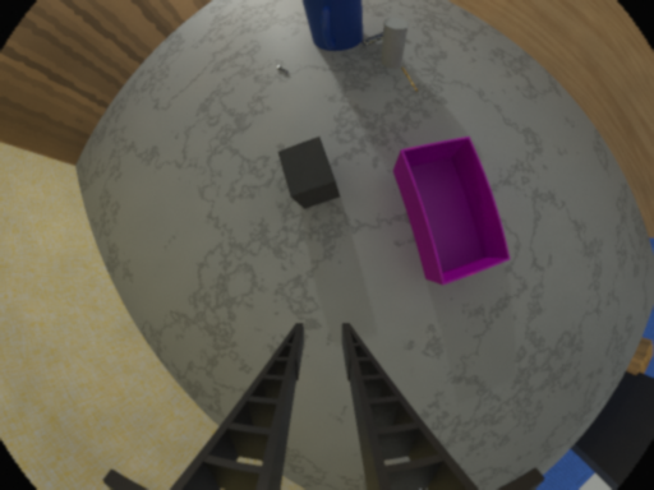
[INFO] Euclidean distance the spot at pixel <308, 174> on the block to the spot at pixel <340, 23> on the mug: 24.5 cm
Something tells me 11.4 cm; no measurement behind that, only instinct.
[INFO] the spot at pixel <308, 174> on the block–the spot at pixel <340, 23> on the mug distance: 24.5 cm
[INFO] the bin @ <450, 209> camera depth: 25.2 cm
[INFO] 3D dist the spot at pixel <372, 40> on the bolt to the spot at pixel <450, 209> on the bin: 28.8 cm
